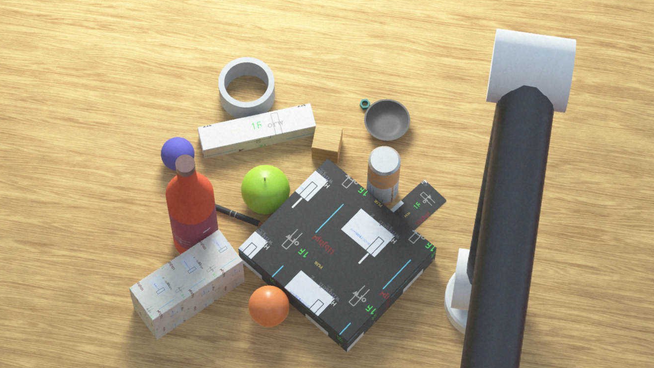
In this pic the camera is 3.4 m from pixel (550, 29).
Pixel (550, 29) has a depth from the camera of 3.4 m.
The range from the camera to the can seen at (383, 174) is 3.1 m.
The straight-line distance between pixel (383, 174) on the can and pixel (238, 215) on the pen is 0.3 m.
